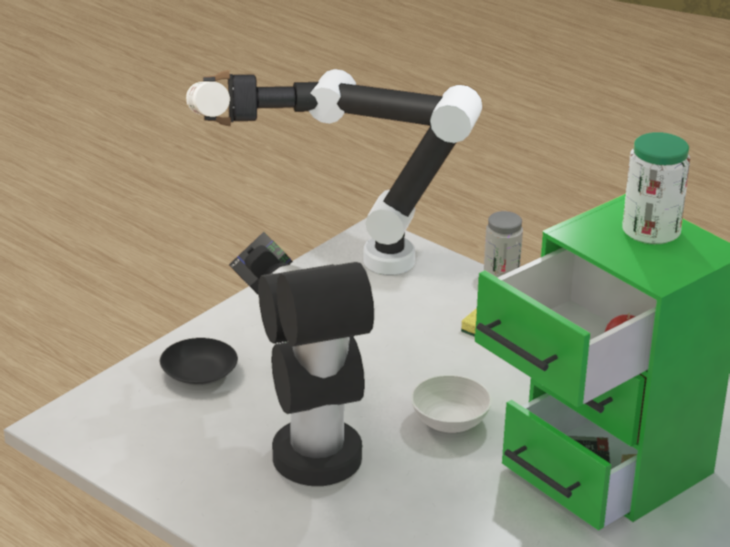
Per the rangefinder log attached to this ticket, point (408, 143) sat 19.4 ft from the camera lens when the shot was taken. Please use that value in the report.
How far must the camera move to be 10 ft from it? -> 9.4 ft
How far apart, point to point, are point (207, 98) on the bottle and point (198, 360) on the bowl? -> approximately 1.7 ft
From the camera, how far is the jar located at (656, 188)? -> approximately 9 ft
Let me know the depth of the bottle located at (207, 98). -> approximately 11.1 ft
